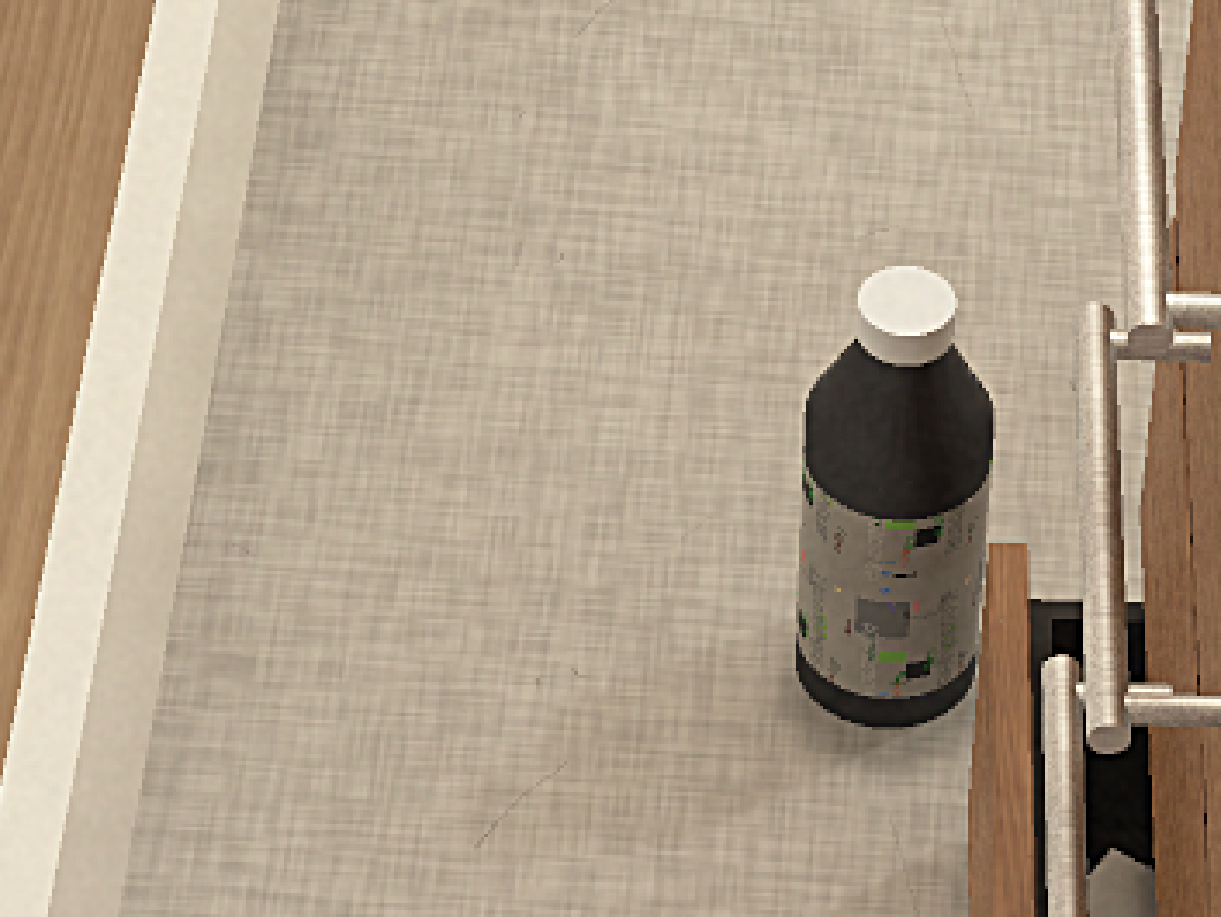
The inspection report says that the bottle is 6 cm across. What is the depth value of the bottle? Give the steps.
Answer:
Physical span = 6.0 cm (as stated)
Edges: (803, 491), (986, 504)
Apparent span = sqrt((986 - 803)^2 + (504 - 491)^2) = 183 px
Focal length: about 5870 px
Depth = focal length * physical span / apparent span = 5870 * 6.0 / 183 = 192.5 cm
